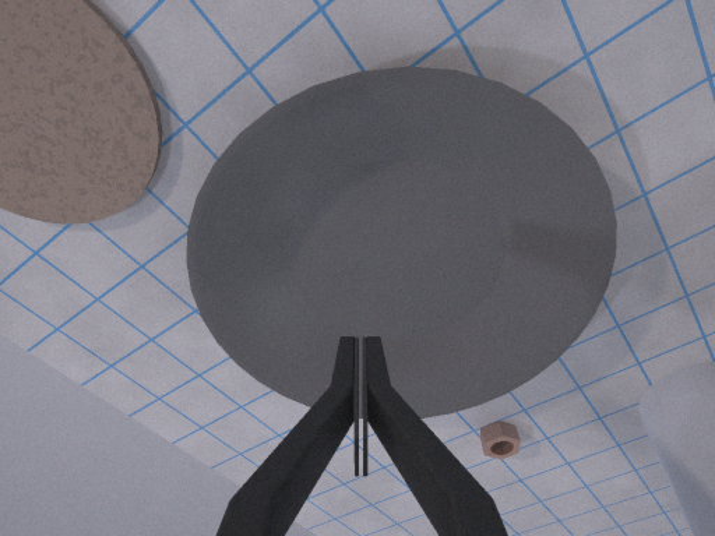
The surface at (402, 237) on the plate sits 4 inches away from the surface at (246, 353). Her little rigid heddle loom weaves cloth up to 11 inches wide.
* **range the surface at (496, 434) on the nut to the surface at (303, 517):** 7 inches
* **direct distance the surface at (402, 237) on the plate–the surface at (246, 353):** 4 inches
